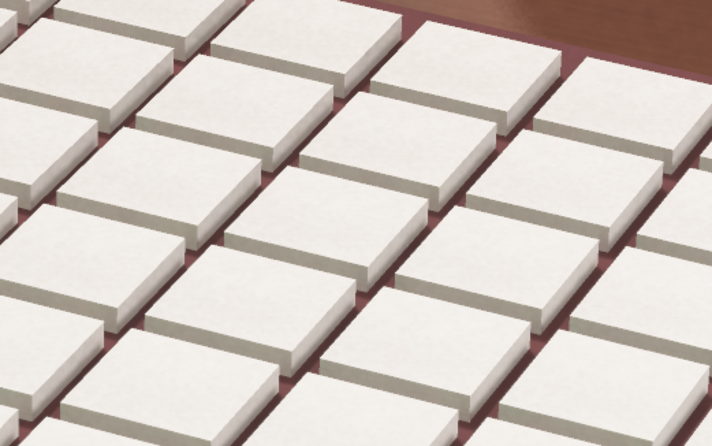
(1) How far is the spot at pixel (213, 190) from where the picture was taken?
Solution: 54.5 cm
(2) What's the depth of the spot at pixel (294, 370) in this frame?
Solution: 51.9 cm
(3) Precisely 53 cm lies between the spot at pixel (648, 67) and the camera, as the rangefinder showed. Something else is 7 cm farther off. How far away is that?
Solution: 60 cm
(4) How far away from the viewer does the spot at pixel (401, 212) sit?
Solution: 49.6 cm
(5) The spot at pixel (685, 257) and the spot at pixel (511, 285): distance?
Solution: 1.9 cm
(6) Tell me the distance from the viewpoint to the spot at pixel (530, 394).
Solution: 46.7 cm
